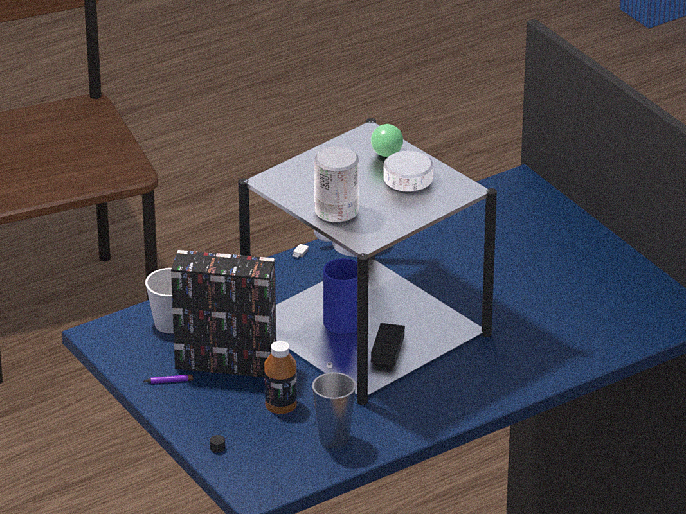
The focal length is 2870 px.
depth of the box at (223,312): 491 centimetres
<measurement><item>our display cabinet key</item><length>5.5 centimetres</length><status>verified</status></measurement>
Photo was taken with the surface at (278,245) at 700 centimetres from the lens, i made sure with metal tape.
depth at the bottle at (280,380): 486 centimetres
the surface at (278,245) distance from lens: 700 centimetres
